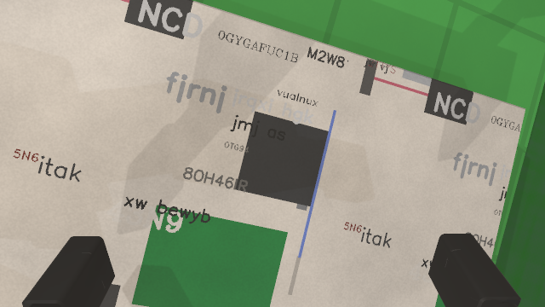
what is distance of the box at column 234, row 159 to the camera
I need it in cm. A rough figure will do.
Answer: 12 centimeters.
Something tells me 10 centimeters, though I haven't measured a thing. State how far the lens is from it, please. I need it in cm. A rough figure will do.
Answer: 12 centimeters.
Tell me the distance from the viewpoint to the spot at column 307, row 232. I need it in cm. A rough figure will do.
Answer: 13 centimeters.
